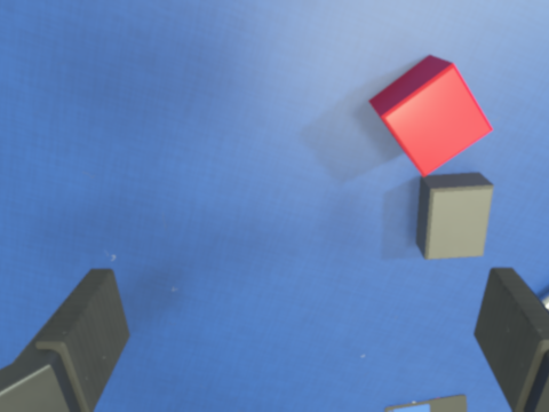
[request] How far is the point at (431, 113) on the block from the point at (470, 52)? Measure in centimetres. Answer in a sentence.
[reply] As the crow flies, the point at (431, 113) on the block to the point at (470, 52) is 4.4 cm.
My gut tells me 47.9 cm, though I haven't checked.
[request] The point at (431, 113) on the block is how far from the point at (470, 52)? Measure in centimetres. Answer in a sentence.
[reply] Between the point at (431, 113) on the block and the point at (470, 52), the distance is 4.4 cm.
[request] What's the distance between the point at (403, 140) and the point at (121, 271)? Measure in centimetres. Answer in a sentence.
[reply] The segment joining the point at (403, 140) and the point at (121, 271) has a length of 16.2 cm.
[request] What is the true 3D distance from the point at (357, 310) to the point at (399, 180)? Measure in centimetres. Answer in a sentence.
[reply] The distance from the point at (357, 310) to the point at (399, 180) is 8.3 cm.
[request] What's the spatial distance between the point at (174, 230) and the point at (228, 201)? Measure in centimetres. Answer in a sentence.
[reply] The vector from the point at (174, 230) to the point at (228, 201) has a length of 3.3 cm.
